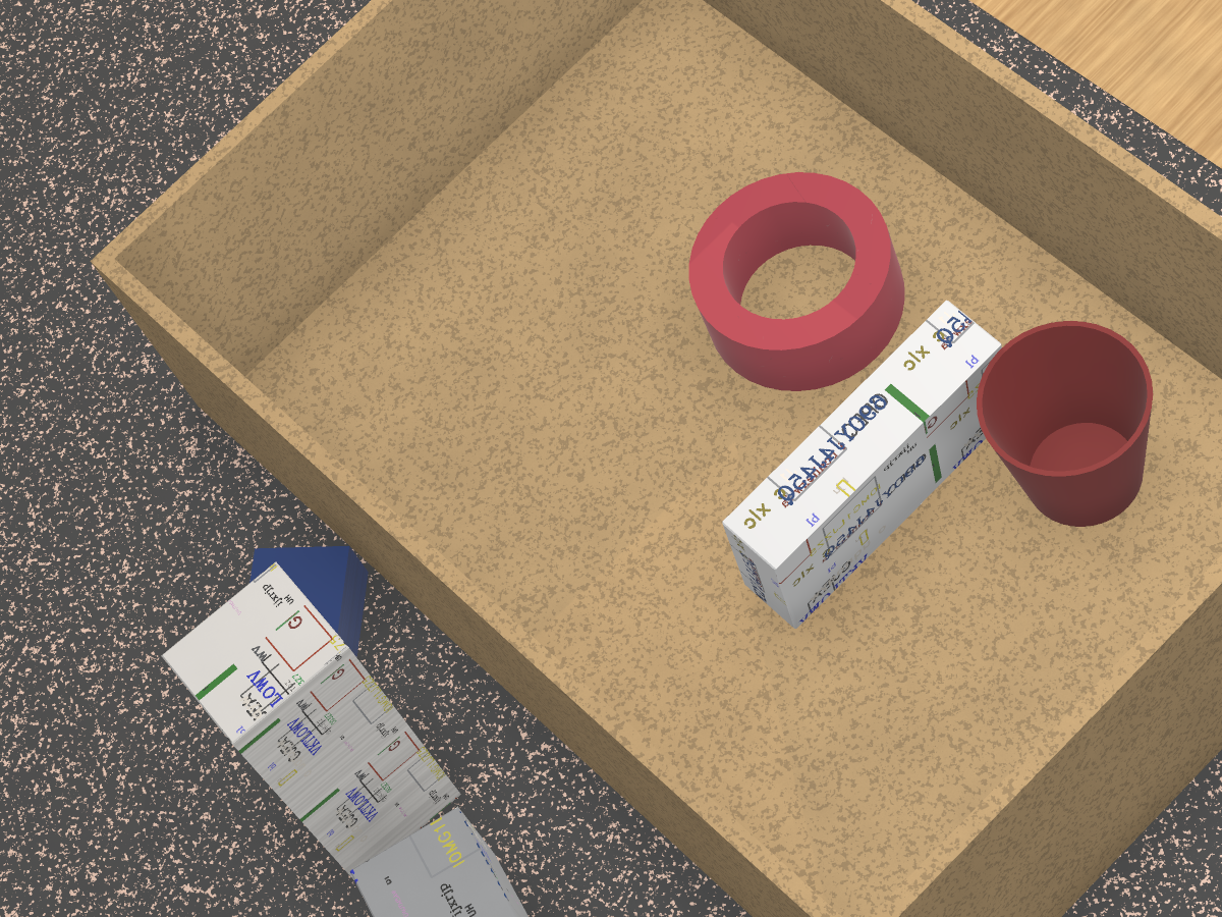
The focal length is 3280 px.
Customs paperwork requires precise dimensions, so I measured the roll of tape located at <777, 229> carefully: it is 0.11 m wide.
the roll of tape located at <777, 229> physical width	0.11 m
